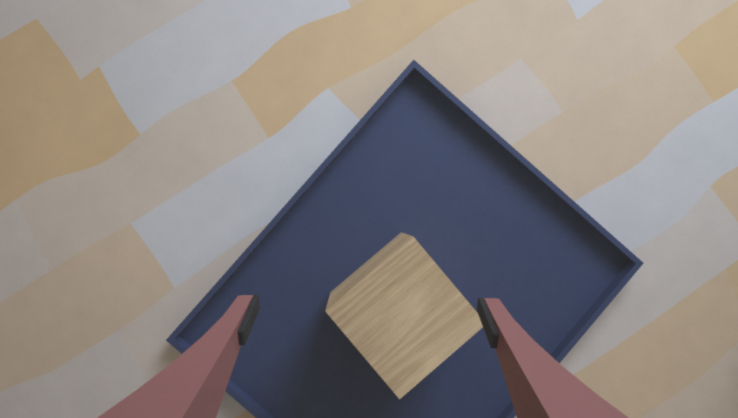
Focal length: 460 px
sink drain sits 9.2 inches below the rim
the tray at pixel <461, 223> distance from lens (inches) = 10.3
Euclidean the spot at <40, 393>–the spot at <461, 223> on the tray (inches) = 10
